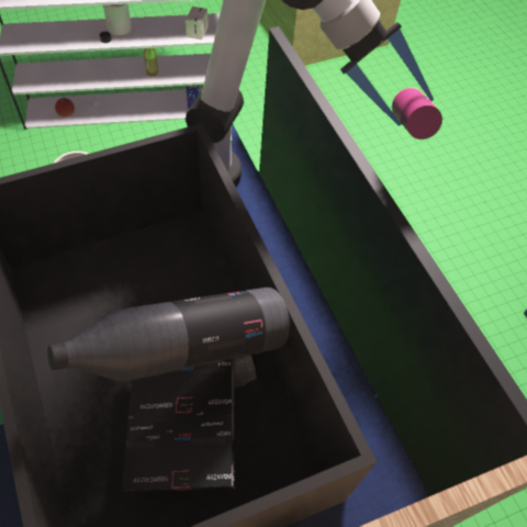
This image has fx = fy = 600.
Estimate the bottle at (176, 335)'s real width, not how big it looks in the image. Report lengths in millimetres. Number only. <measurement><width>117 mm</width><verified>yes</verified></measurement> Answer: 117
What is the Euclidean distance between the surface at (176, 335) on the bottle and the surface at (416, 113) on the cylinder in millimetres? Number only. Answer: 653
